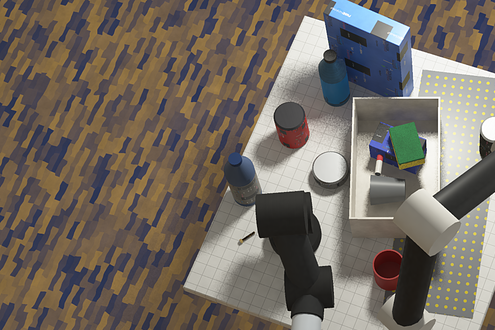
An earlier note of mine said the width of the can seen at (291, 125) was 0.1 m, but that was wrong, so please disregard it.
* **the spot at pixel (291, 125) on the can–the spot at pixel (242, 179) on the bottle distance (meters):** 0.19
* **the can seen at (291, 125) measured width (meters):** 0.07
